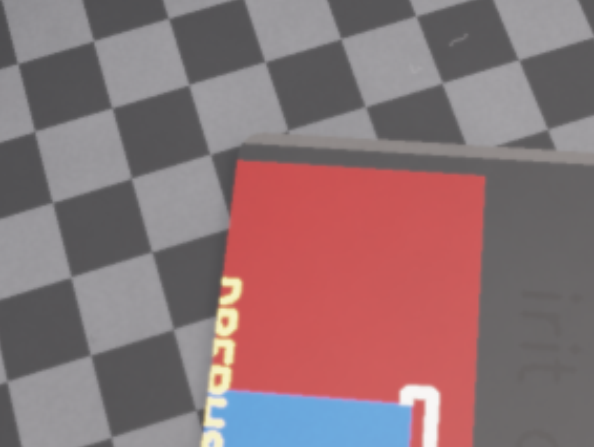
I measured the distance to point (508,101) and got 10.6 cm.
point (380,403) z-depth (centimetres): 9.6
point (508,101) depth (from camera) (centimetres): 10.6
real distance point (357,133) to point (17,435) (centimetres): 4.4
